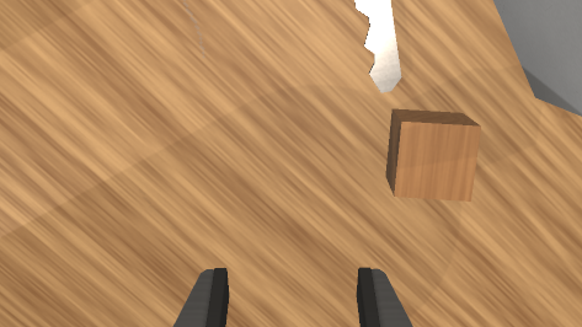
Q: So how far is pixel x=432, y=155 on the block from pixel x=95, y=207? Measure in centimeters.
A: 9.3 centimeters
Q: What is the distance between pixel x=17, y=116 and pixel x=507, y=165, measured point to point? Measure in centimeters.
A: 13.3 centimeters
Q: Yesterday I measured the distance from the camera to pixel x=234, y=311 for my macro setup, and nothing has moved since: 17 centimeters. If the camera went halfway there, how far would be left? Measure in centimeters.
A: 8.5 centimeters
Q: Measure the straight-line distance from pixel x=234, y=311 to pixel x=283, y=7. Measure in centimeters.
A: 8.5 centimeters
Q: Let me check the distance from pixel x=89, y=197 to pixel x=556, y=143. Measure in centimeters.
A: 12.5 centimeters
